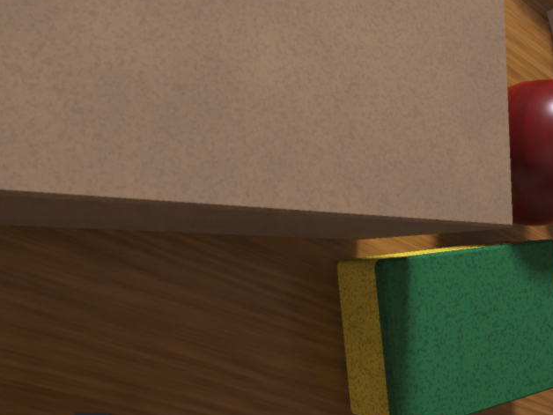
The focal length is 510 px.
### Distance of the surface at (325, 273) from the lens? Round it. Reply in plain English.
That's 19 centimetres.

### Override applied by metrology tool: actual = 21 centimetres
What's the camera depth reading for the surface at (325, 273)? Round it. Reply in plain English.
21 centimetres, as you mentioned.

